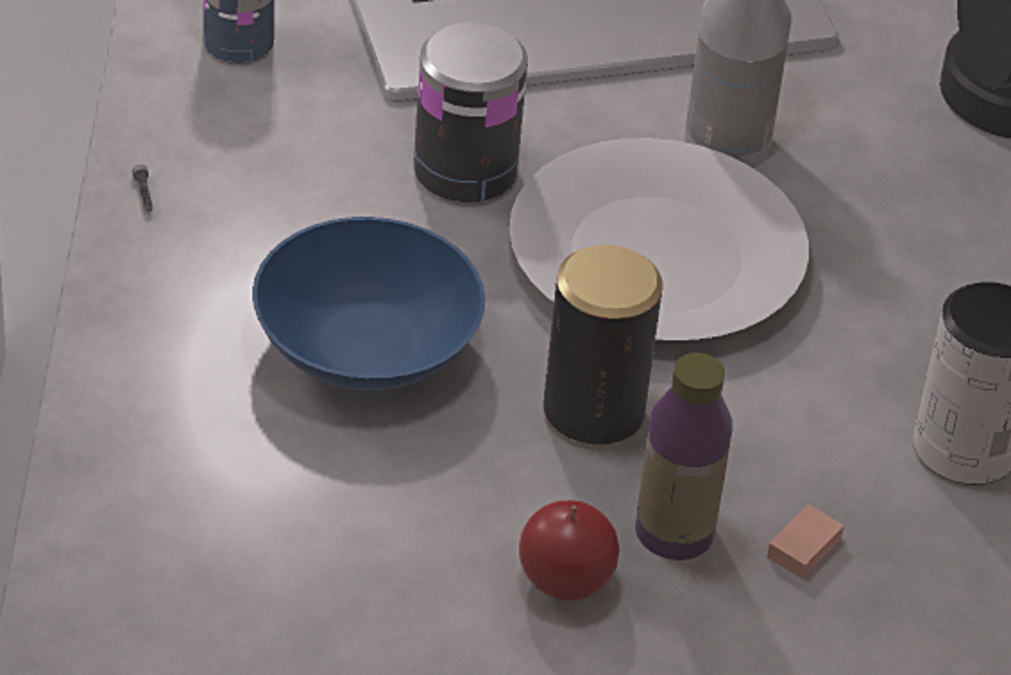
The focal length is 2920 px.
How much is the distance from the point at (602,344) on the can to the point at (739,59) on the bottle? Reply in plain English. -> Straight-line distance, the point at (602,344) on the can to the point at (739,59) on the bottle: 1 foot.
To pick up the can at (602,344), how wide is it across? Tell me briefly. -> Measured across, the can at (602,344) comes to 0.2 feet.
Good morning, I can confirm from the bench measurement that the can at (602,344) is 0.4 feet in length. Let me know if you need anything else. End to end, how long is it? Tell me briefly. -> Along its longest axis, the can at (602,344) measures 0.4 feet.
